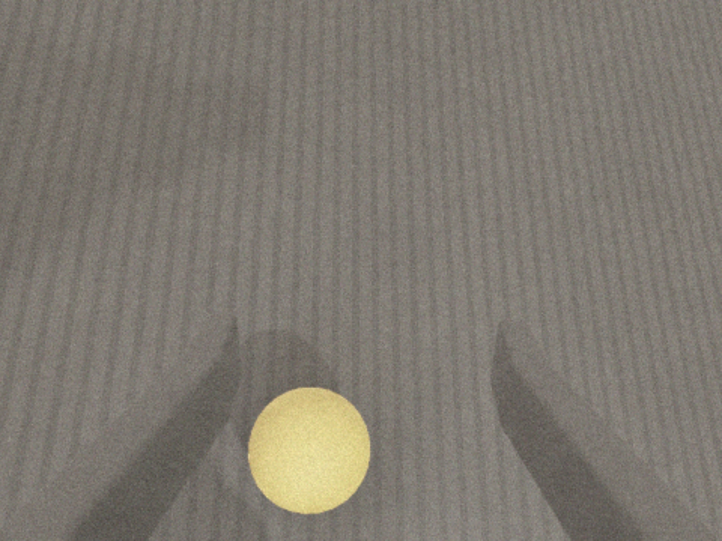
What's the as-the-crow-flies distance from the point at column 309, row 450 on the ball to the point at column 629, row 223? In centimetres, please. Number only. 25.4
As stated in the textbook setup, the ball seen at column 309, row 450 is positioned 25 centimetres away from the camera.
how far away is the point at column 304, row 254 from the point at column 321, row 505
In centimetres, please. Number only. 13.3
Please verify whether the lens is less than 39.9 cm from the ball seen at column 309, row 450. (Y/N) Y
